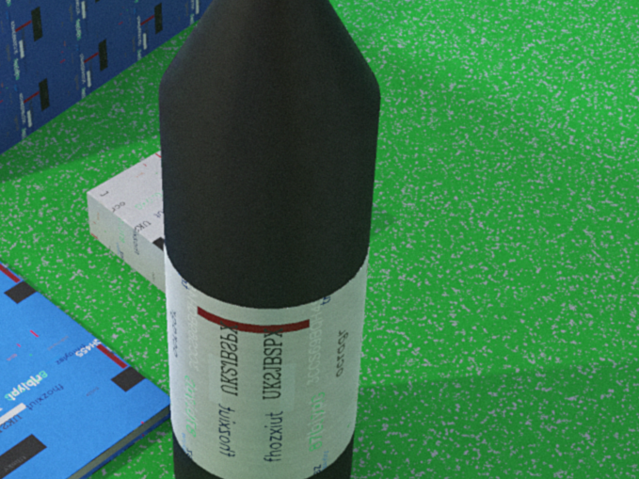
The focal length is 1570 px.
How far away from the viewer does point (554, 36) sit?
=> approx. 41 in
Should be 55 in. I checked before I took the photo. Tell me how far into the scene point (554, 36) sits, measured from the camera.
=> 55 in
